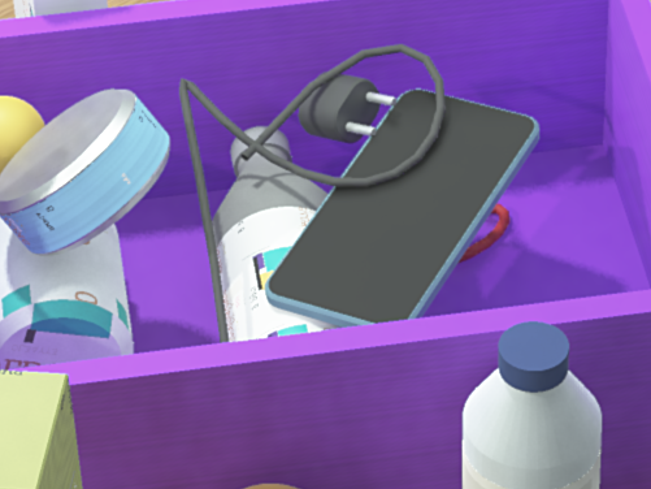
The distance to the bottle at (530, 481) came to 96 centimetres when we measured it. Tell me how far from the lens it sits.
96 centimetres

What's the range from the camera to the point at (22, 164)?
About 106 centimetres

